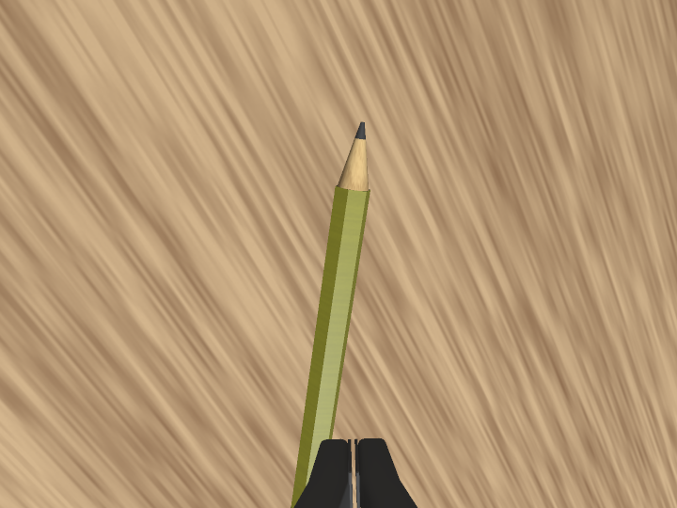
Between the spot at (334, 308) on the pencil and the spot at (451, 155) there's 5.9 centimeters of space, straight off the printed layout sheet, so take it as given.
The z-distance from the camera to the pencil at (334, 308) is 16.2 centimeters.
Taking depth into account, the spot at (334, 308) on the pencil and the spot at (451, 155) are 5.9 centimeters apart.
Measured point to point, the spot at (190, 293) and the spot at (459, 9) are 11.3 centimeters apart.
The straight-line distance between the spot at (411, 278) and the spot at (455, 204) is 2.8 centimeters.
